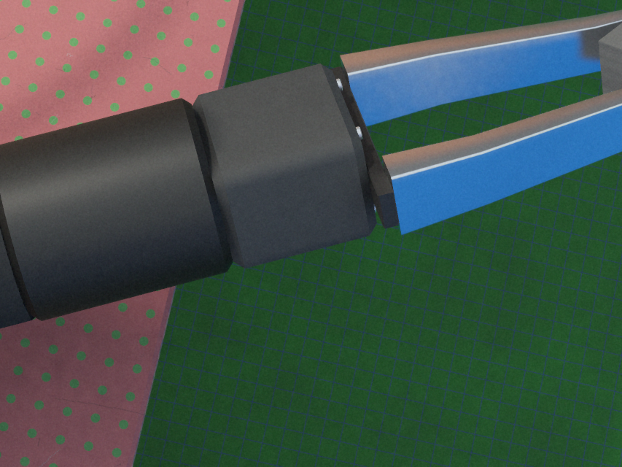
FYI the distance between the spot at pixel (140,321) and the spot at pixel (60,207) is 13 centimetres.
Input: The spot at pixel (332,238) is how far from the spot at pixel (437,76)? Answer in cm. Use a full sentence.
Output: The direct distance between the spot at pixel (437,76) and the spot at pixel (332,238) works out to 8.3 cm.
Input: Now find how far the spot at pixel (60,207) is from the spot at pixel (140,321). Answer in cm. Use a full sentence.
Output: A straight line from the spot at pixel (140,321) to the spot at pixel (60,207) would be 13 cm long.
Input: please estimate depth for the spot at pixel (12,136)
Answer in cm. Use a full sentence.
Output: The camera is separated from the spot at pixel (12,136) by 79.2 cm.
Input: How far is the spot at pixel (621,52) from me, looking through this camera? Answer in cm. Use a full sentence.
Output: Measured from the camera, the spot at pixel (621,52) is 69.4 cm away.
